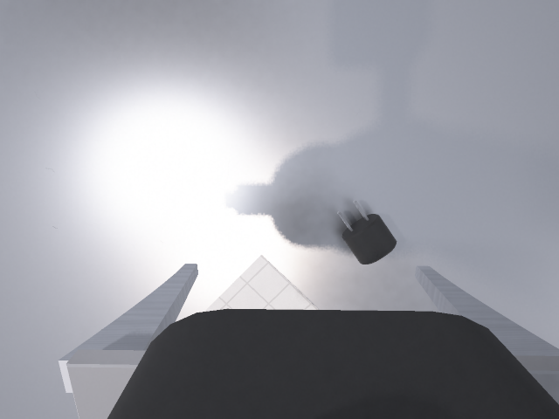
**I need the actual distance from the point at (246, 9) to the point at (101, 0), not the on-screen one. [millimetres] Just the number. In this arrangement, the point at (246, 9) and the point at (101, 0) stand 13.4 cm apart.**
134

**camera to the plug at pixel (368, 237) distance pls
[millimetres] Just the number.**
284

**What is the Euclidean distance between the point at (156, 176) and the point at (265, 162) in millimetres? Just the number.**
108

